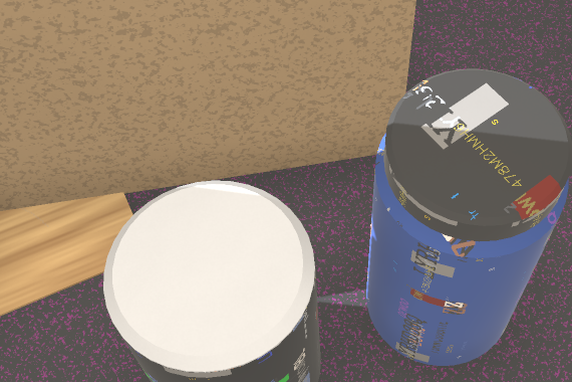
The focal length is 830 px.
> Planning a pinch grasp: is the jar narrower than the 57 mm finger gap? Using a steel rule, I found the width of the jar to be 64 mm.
Nope.
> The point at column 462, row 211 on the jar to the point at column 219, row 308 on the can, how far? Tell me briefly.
Straight line: 88 mm.
